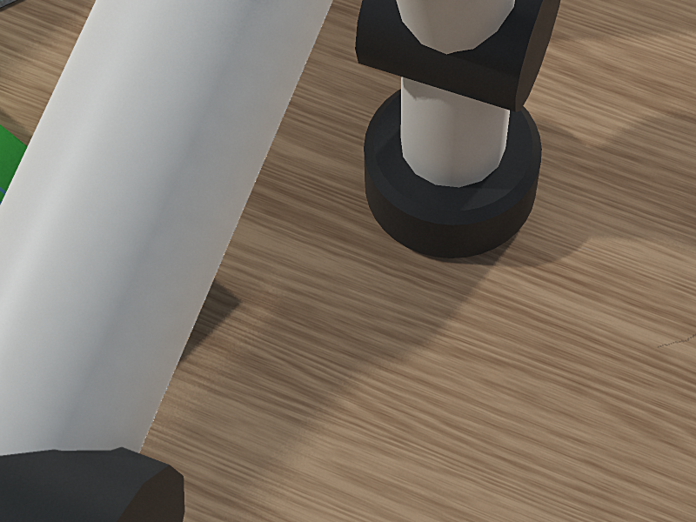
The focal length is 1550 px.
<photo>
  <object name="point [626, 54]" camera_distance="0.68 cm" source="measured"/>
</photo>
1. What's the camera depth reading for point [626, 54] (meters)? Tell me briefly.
It looks closer to 0.679 m, so I'd double-check that 0.68 cm.
